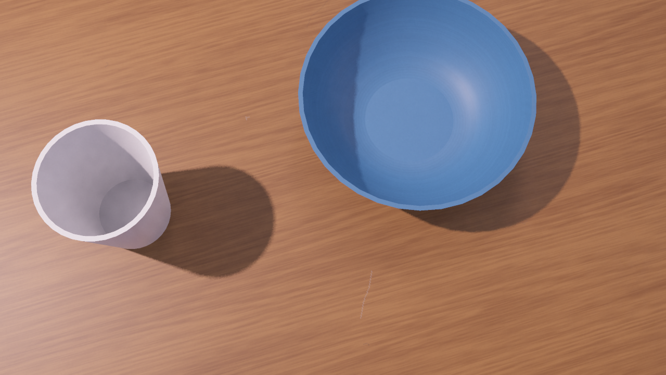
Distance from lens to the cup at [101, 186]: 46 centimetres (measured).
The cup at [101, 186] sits 46 centimetres from the camera.
